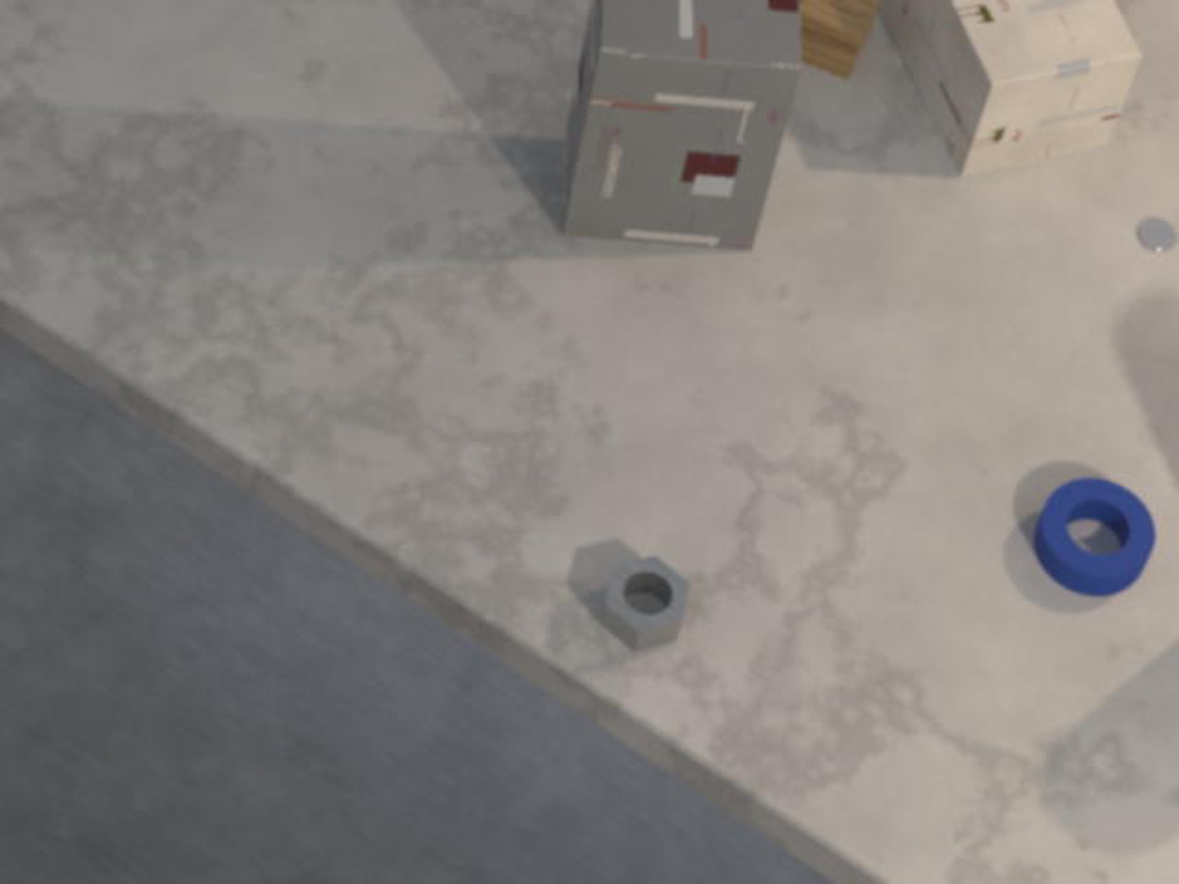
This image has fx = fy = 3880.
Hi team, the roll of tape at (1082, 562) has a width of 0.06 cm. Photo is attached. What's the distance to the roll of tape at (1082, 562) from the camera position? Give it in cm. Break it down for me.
0.06 cm can't be right, so I'll go by the picture.
Actual span ≈ 5.7 cm
Edge pixels: (1042, 515), (1147, 560)
Span in the image = √((1147 - 1042)² + (560 - 515)²) = 114 px
Distance from the camera = focal length × actual span / span in the image = 3880 × 5.7 / 114 = 194.0 cm
